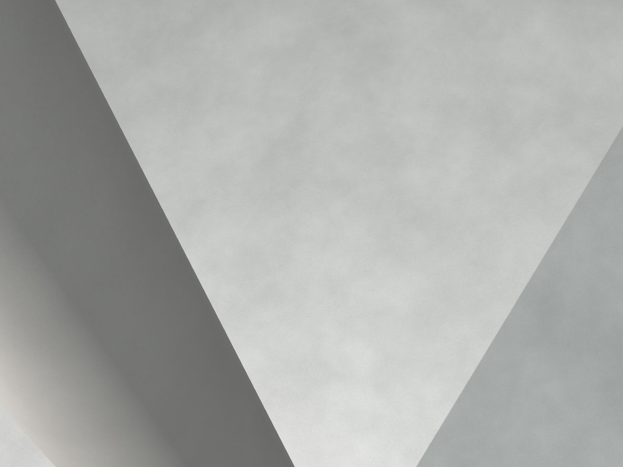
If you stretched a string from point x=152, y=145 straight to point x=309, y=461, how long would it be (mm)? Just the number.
278
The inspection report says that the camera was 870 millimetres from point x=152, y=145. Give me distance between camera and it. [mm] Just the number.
870
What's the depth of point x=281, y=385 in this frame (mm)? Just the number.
758
